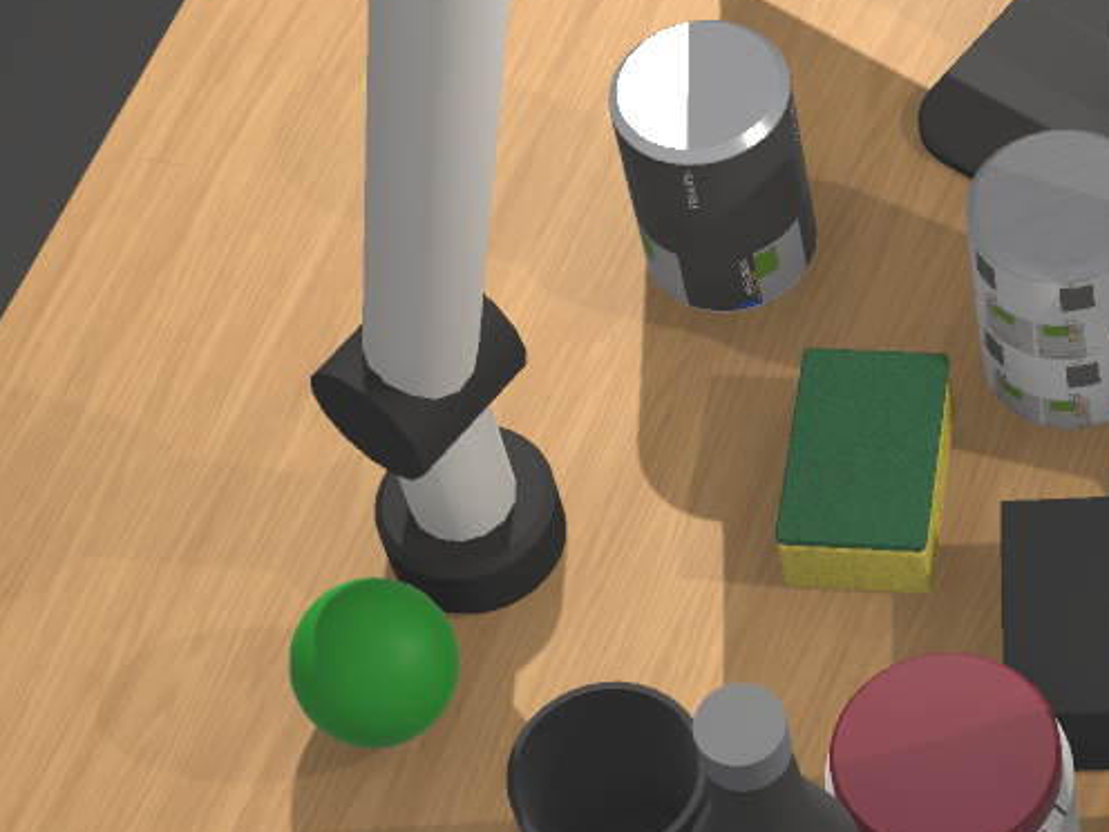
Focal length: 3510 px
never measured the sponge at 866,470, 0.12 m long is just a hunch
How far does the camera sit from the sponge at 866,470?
Somewhere near 1.39 m.
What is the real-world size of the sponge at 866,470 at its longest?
0.1 m end to end.
